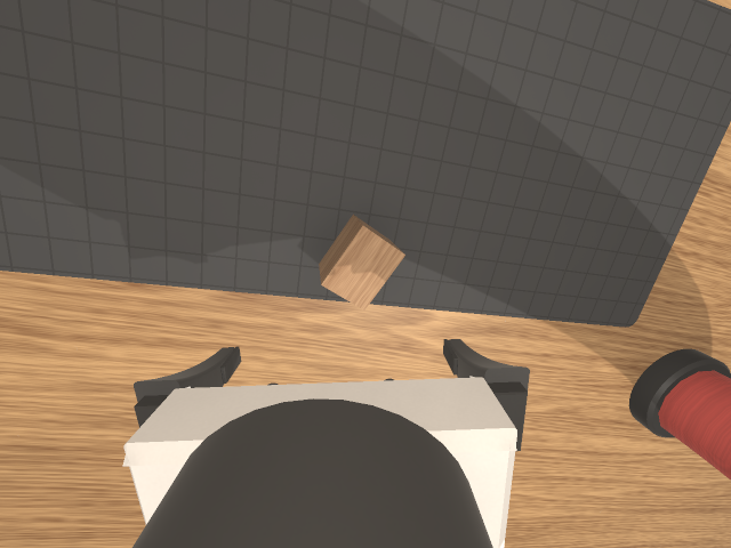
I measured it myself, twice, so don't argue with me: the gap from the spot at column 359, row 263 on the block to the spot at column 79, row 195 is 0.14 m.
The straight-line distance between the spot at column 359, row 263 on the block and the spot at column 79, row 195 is 0.14 m.
